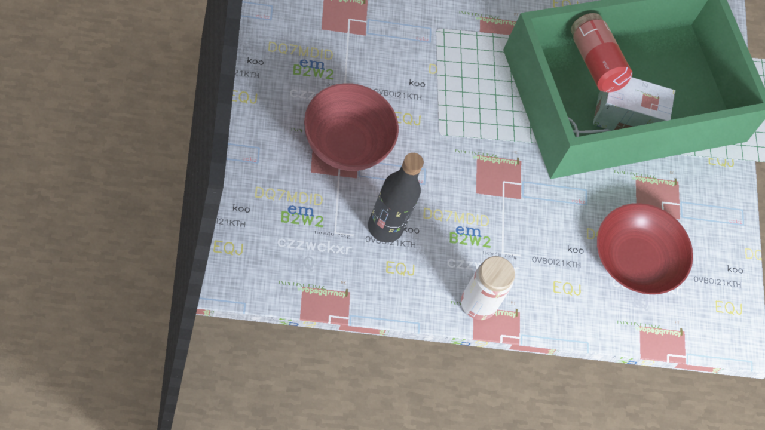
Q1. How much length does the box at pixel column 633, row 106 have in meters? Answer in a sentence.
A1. My estimate is 0.13 m.

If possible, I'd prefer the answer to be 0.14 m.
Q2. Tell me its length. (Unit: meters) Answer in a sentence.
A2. My estimate is 0.13 m.

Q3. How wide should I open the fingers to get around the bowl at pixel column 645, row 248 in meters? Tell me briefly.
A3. 0.17 m or so.

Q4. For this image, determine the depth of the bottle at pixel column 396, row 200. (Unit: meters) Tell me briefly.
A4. 2.52 m, roughly.

